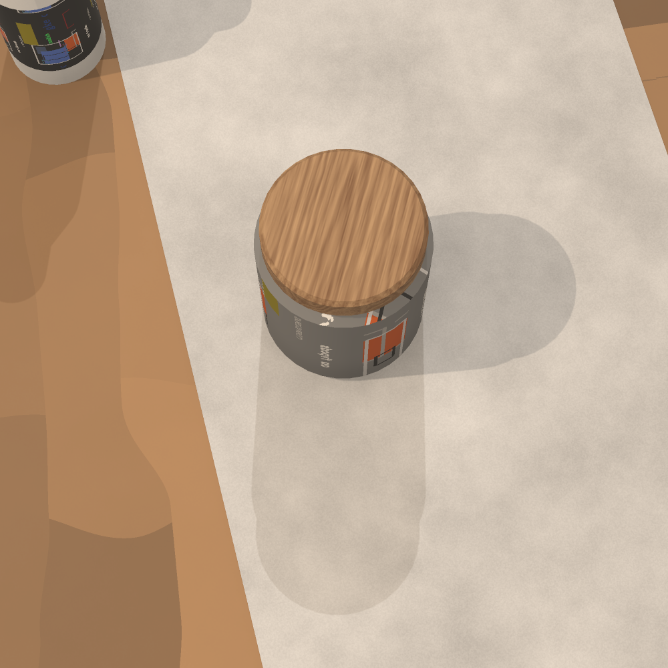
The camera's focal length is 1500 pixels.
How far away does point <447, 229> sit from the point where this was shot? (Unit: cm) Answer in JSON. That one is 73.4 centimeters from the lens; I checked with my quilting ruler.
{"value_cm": 73.4}
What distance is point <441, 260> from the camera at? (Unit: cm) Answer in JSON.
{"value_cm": 72.9}
